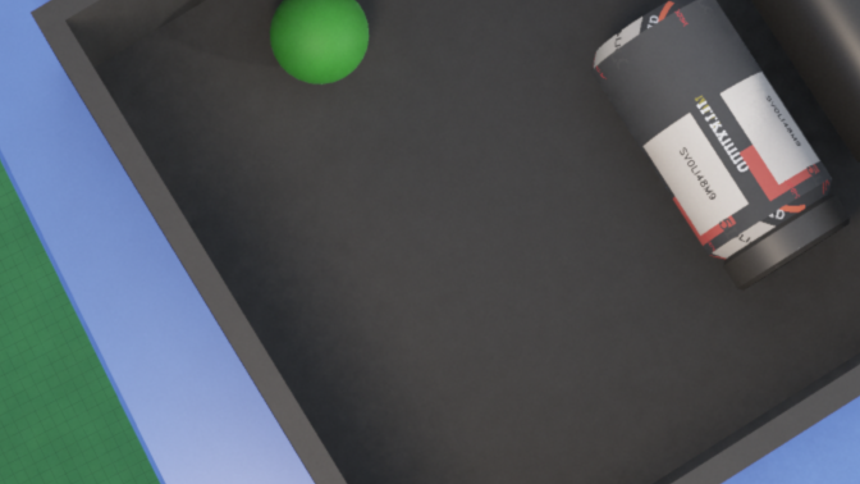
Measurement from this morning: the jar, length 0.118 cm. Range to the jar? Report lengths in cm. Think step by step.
0.118 cm can't be right, so I'll go by the picture.
Actual size ~ 11.8 cm
Edges: (642, 16), (796, 257)
Apparent size = sqrt((796 - 642)**2 + (257 - 16)**2) = 286 px
Focal length ~ 2880 px
Depth = focal length * actual size / apparent size = 2880 * 11.8 / 286 = 118.8 cm
